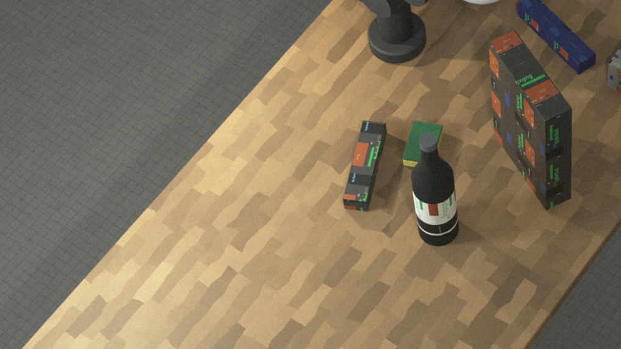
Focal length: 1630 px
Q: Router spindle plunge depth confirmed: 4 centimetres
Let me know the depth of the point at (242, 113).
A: 325 centimetres
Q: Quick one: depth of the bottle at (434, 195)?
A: 288 centimetres
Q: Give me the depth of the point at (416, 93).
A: 323 centimetres
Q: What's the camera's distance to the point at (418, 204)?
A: 293 centimetres
